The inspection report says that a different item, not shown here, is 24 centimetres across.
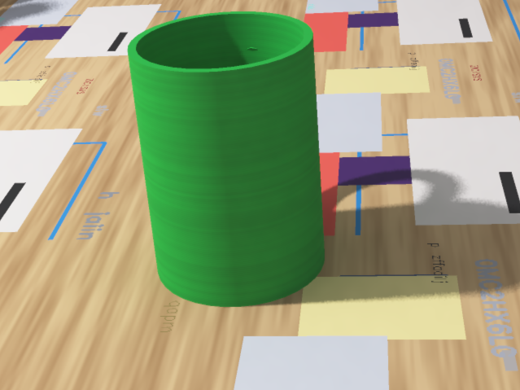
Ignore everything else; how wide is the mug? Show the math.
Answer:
Distance ≈ 36.1 cm
Endpoints: (143, 165), (319, 153)
Size in pixels = √((319 - 143)² + (165 - 153)²) = 176 px
Focal length ≈ 1000 px
True size = distance · size in pixels / focal length = 36.1 · 176 / 1000 = 6.4 cm
